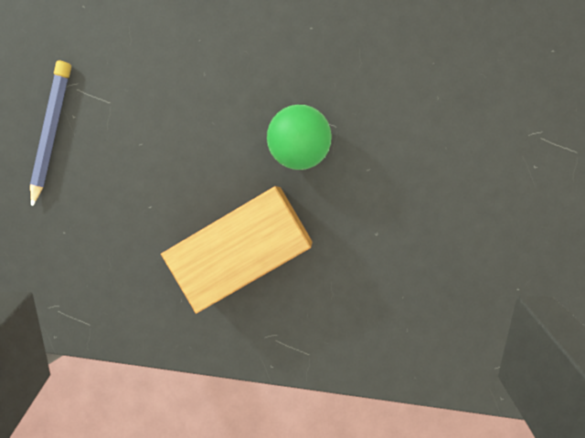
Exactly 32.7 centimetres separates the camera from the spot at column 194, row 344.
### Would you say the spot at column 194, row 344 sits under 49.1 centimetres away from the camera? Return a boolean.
True

